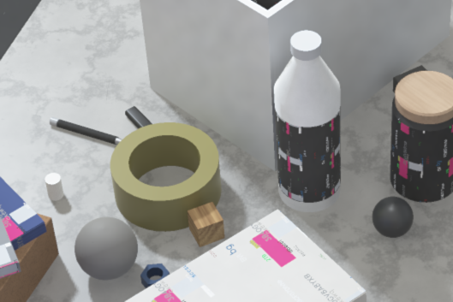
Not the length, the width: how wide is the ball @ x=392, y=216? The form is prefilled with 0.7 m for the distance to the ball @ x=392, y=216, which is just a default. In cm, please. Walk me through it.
Distance ≈ 151.6 cm
Edge pixels: (372, 217), (413, 217)
Size in the image = 413 - 372 = 41 px
Focal length ≈ 1480 px
Actual size = distance · size in the image / focal length = 151.6 · 41 / 1480 = 4.2 cm
